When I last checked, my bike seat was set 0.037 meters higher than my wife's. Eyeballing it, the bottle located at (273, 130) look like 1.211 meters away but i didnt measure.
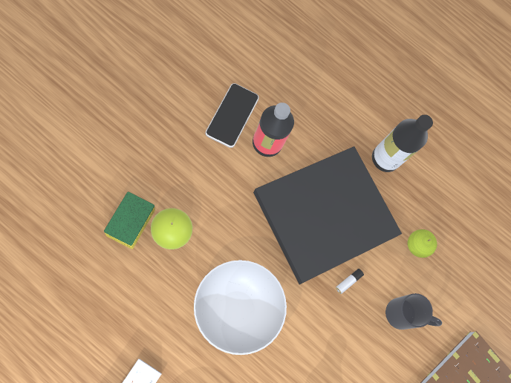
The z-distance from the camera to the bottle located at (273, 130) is 1.076 meters.
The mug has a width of 0.092 meters.
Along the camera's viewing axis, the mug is 1.15 meters out.
